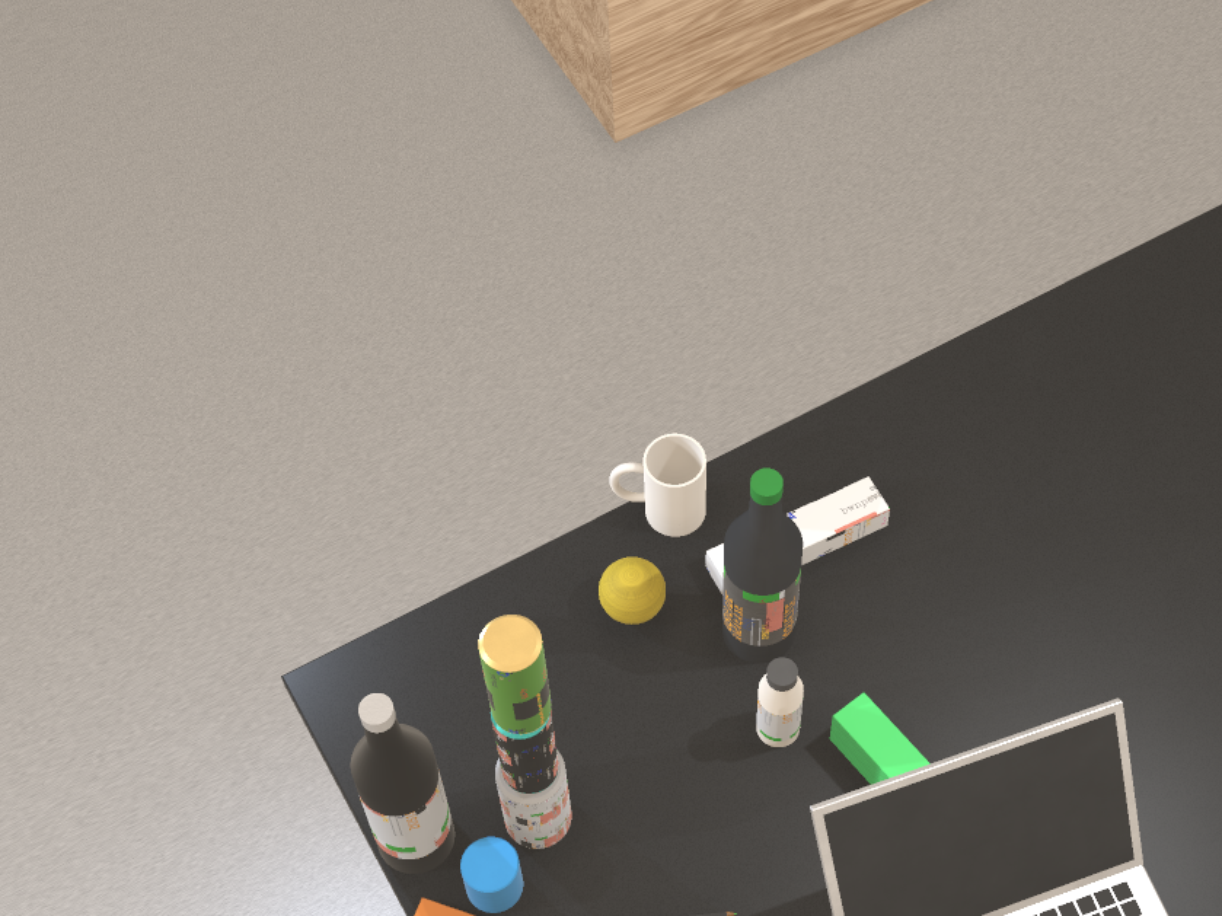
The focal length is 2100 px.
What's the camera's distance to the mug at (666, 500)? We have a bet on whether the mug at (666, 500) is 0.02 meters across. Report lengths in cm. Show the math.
True size ~ 8.9 cm
Endpoints: (644, 455), (704, 515)
Apparent size = sqrt((704 - 644)**2 + (515 - 455)**2) = 85 px
Depth = focal length * true size / apparent size = 2100 * 8.9 / 85 = 219.9 cm
